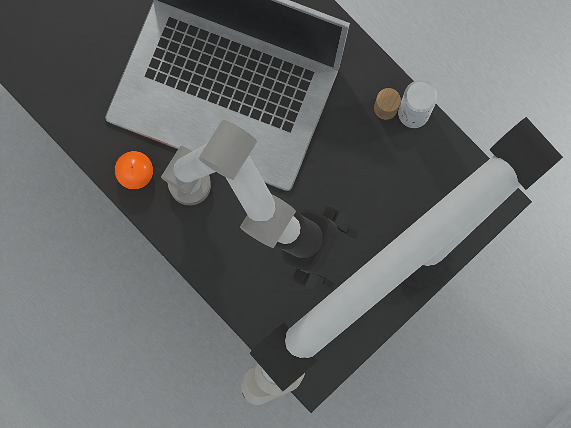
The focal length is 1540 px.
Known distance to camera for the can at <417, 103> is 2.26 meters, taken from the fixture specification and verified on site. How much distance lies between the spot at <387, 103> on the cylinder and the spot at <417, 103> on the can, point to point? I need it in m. 0.08 meters
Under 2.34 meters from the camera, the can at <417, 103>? yes
